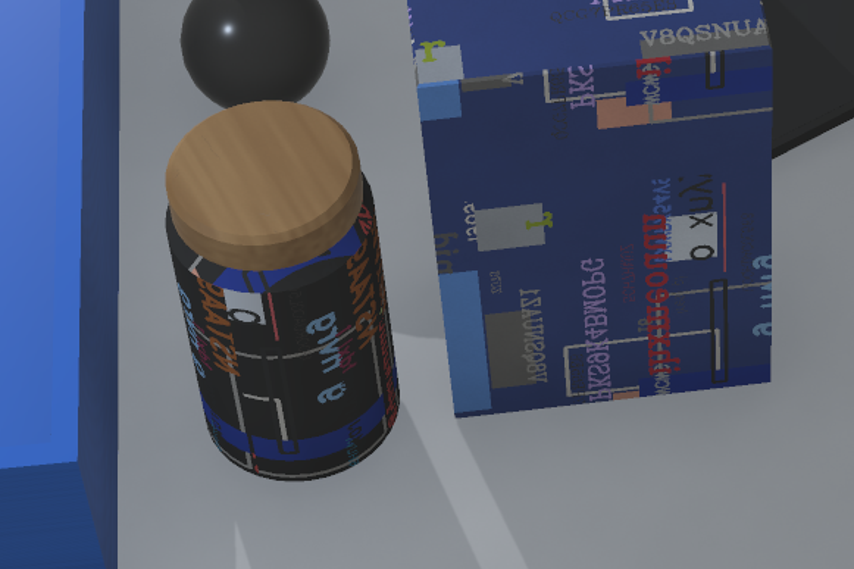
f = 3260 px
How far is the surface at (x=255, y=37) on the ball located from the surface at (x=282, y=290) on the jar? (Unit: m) approximately 0.163m
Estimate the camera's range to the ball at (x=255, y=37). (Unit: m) approximately 1.068m
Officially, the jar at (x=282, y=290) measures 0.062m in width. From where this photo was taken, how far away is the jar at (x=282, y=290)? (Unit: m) approximately 0.976m
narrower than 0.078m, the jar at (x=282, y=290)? yes
